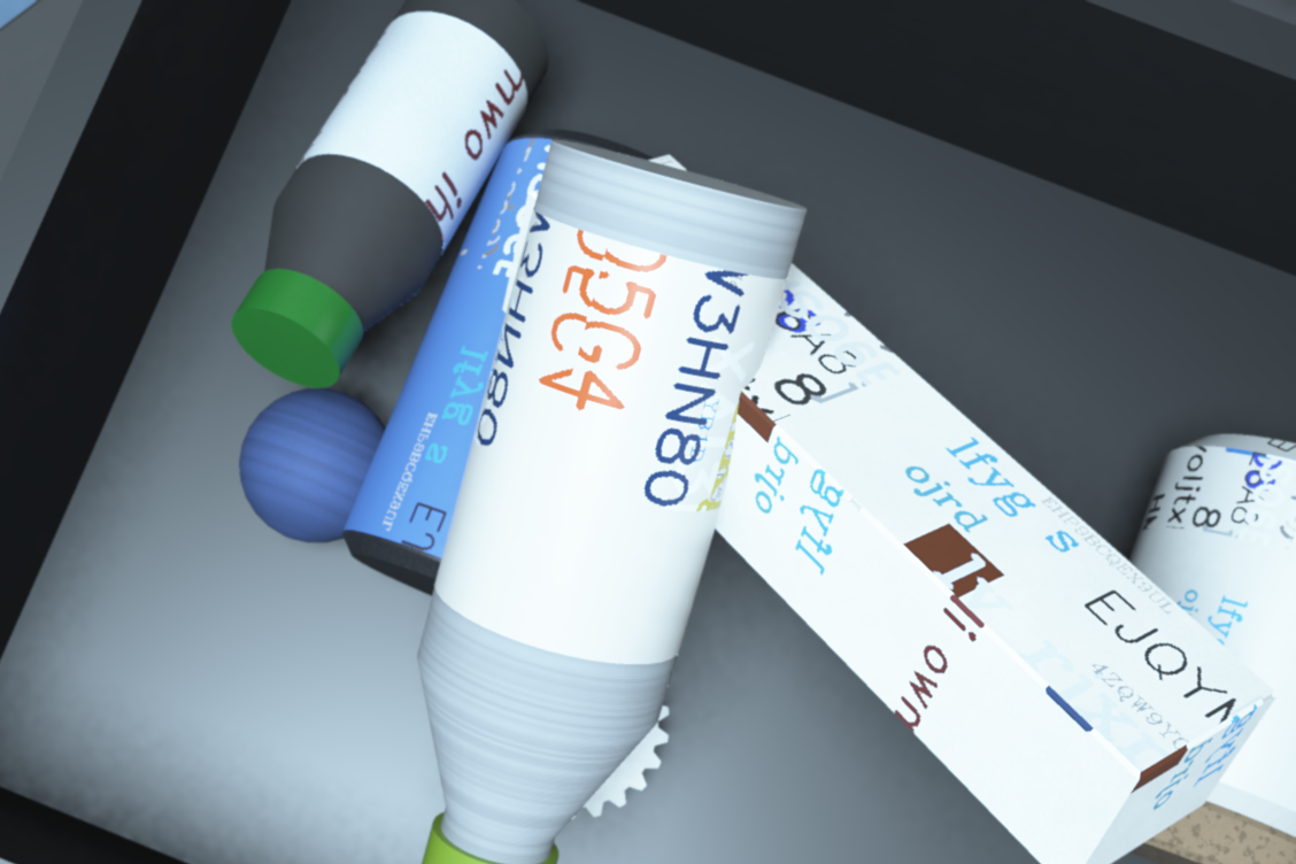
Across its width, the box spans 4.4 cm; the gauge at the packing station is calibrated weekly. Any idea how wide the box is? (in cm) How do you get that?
True size ≈ 4.4 cm (given)
There's nothing to calculate: the width is 4.4 cm.
